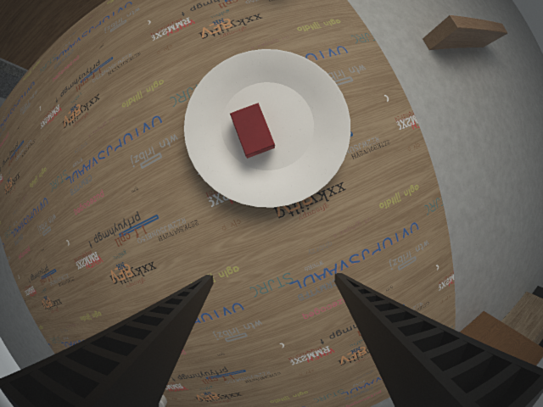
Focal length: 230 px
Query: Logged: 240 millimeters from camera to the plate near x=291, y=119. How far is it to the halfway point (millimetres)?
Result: 120
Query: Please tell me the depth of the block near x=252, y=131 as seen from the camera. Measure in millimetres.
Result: 219
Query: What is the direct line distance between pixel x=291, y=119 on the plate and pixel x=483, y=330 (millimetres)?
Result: 1693
